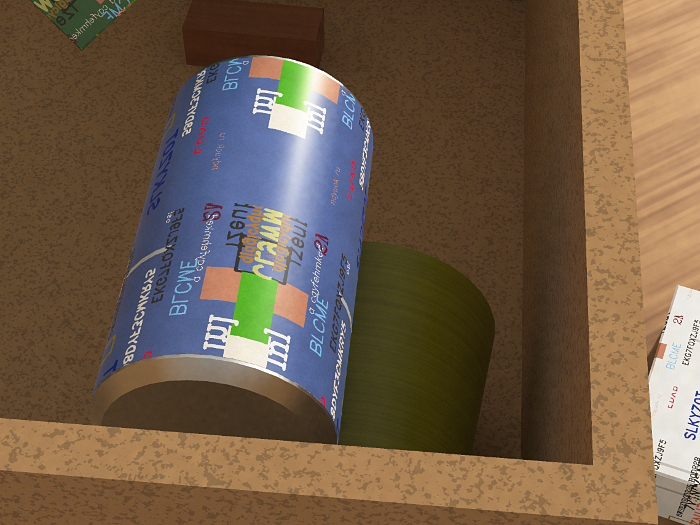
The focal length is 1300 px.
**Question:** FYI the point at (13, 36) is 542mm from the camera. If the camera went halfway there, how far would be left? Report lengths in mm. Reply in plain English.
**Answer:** It works out to 271mm.

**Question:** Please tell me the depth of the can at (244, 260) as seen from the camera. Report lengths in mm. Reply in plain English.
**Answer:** 293mm.

